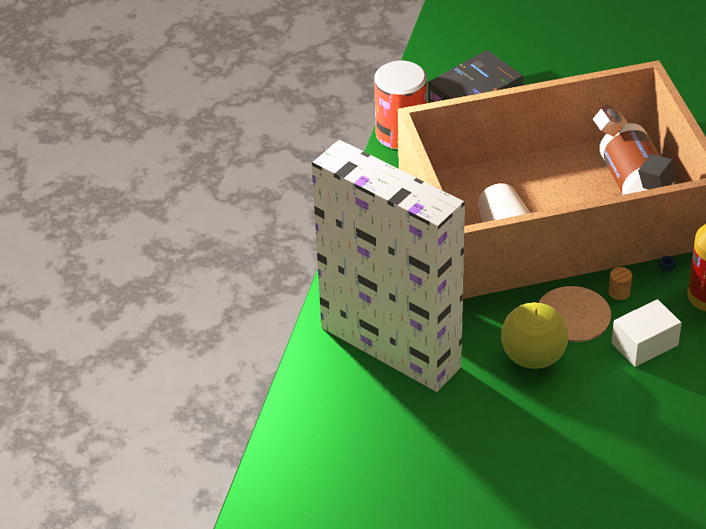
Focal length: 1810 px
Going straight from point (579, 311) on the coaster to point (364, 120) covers 6 ft.
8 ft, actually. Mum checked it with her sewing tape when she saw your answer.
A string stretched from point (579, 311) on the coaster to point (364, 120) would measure 8 ft.
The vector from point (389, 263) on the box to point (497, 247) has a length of 1 ft.
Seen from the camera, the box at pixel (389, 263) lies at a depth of 10 ft.
